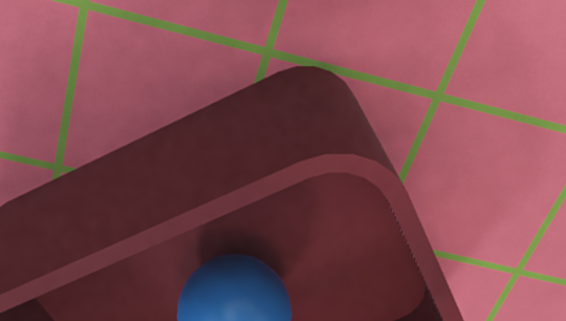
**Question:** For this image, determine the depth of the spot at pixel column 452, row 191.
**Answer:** About 216 mm

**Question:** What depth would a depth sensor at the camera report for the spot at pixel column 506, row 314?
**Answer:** About 245 mm

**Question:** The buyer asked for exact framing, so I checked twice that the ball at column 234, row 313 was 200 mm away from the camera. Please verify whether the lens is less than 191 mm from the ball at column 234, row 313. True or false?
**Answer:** False

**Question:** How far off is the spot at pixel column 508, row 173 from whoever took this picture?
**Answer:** About 232 mm

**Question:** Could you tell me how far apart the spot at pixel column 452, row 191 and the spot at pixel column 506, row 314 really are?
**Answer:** About 71 mm

